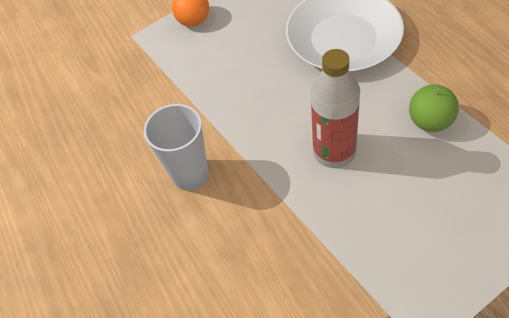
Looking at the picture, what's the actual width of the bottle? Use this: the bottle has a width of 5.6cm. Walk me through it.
True span ~ 5.6 cm (from the question)
There's nothing to calculate: the width is 5.6 cm.
